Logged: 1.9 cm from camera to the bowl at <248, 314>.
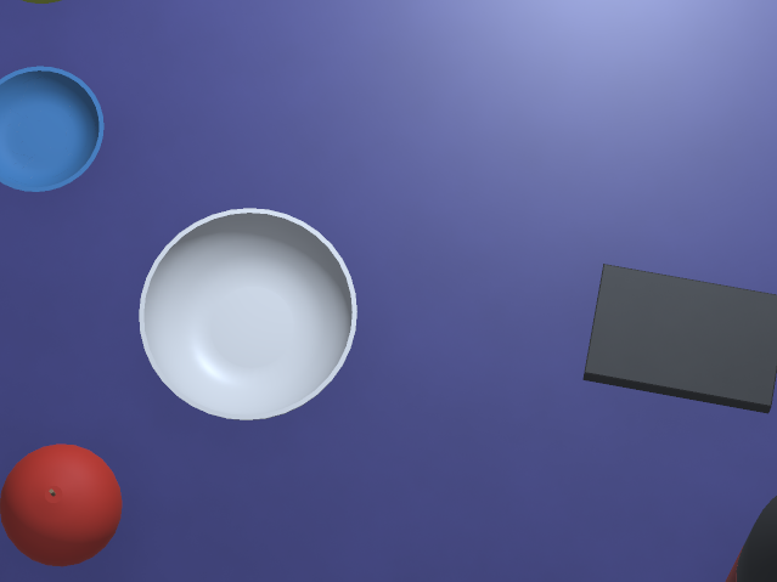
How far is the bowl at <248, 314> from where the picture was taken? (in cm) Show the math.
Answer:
1.9 cm can't be right, so I'll go by the picture.
True size ≈ 13.5 cm
Opposite edges: (171, 390), (323, 238)
Apparent size = √((323 - 171)² + (390 - 238)²) = 215 px
Focal length ≈ 3000 px
Distance from the camera = focal length × true size / apparent size = 3000 × 13.5 / 215 = 188.4 cm
